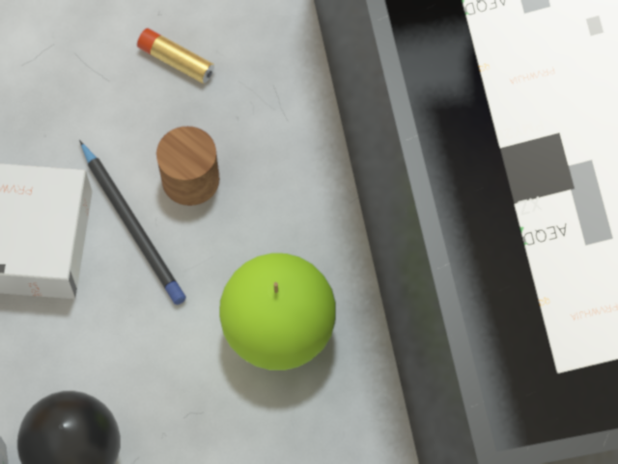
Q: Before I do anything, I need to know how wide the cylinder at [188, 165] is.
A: 34 mm
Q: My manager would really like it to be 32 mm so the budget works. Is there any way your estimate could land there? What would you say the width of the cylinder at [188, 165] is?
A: 34 mm
